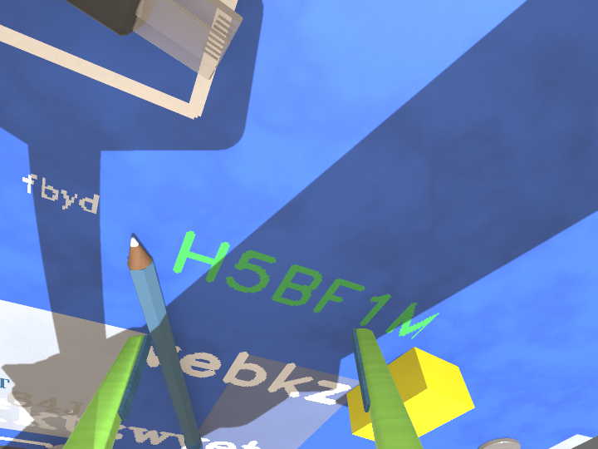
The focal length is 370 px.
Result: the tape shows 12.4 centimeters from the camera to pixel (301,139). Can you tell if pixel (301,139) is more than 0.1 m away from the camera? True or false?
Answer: true
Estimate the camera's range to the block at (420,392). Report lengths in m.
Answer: 0.182 m
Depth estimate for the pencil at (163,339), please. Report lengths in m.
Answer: 0.172 m
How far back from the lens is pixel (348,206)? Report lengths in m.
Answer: 0.141 m
